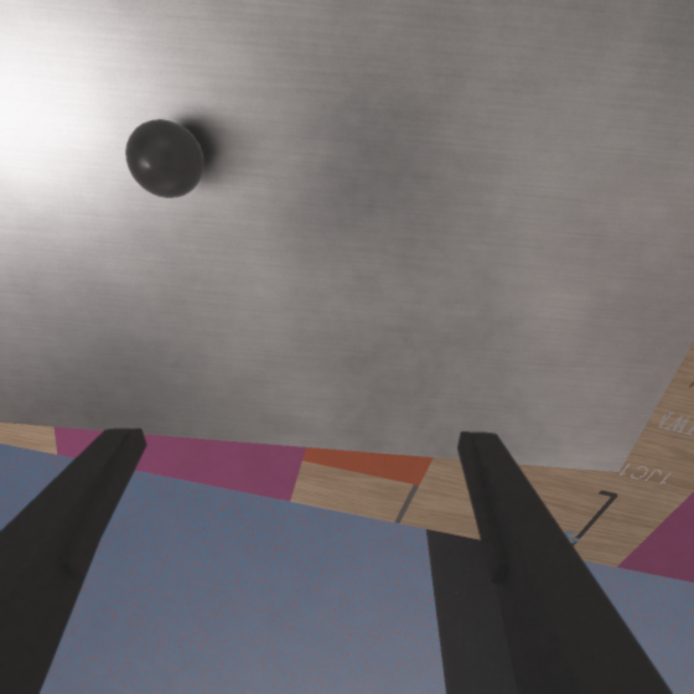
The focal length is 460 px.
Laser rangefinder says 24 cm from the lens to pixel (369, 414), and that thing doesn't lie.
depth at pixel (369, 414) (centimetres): 24
